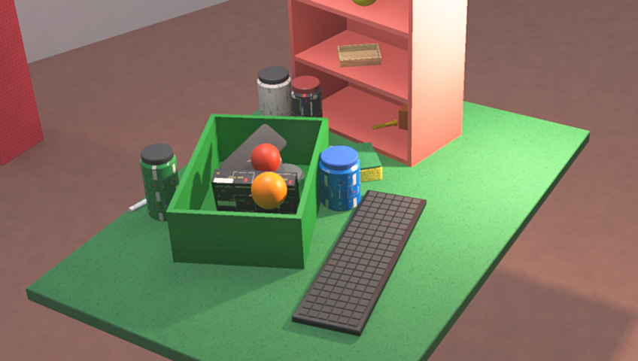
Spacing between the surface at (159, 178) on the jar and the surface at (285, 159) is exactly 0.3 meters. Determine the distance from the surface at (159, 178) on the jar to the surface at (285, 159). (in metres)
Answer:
0.3 m
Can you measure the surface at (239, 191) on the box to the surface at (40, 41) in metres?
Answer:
2.73 m
